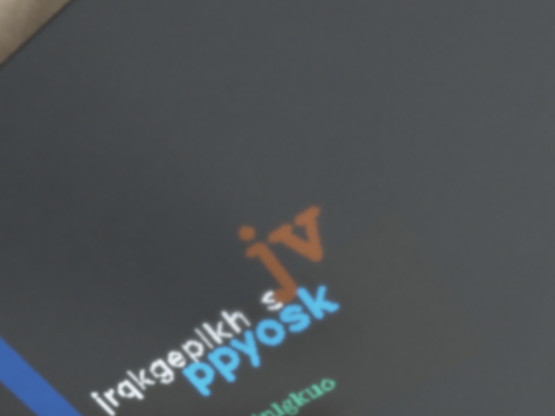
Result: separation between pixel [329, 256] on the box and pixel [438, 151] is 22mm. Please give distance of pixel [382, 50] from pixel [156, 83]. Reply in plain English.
I get 31mm.

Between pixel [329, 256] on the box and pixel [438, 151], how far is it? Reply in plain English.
It's 22mm, as stated.

